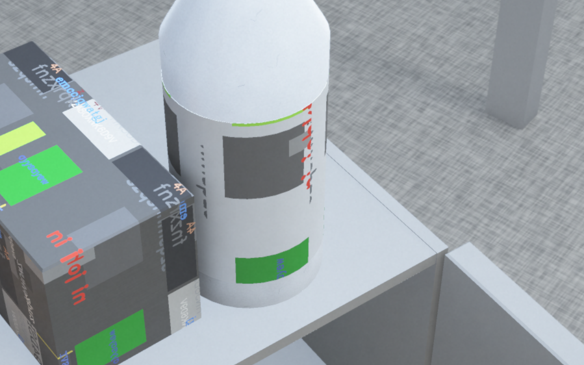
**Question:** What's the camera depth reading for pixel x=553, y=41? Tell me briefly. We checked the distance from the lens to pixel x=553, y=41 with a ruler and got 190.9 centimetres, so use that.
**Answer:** The depth of pixel x=553, y=41 is 190.9 centimetres.

